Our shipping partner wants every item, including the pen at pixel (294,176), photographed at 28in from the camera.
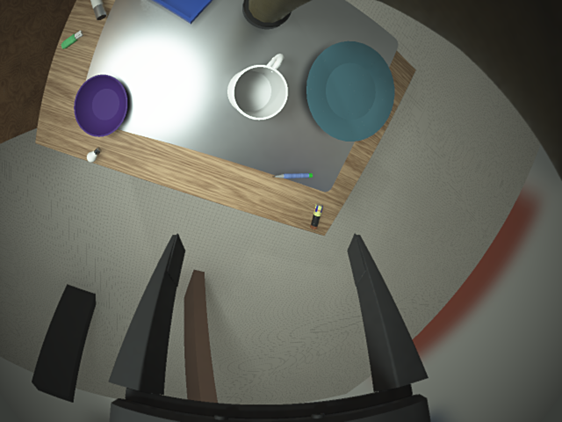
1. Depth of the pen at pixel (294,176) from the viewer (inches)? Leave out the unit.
20.5
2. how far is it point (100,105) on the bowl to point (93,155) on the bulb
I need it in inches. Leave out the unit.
3.8
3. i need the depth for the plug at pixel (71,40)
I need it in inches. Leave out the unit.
9.8
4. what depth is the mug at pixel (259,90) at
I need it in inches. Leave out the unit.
16.5
